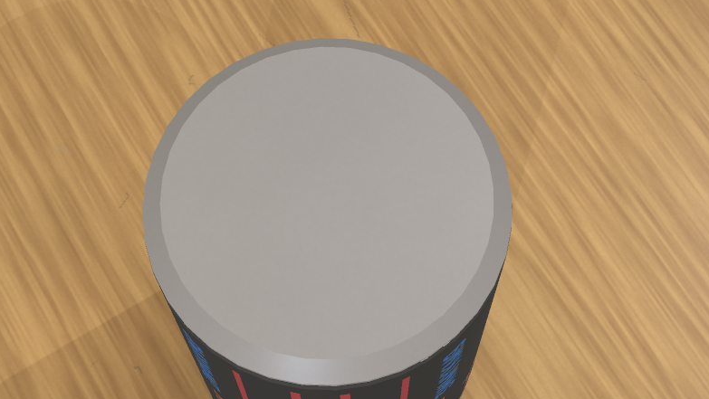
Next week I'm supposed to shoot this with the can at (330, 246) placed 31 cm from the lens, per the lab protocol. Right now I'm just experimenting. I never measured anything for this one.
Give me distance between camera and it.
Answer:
27.5 cm
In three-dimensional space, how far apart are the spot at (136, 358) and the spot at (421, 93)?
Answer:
13.5 cm
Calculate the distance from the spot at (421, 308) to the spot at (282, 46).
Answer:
6.4 cm
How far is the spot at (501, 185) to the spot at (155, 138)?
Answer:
14.9 cm
